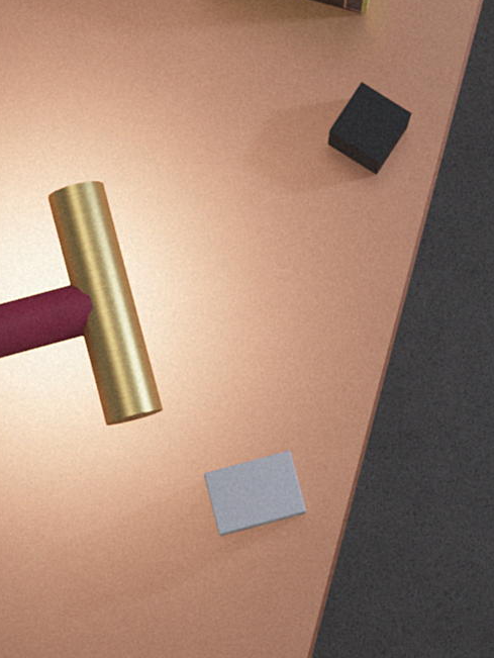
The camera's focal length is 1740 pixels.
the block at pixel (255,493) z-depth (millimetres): 769
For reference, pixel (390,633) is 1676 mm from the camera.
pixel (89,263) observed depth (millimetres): 798
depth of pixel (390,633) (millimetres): 1676
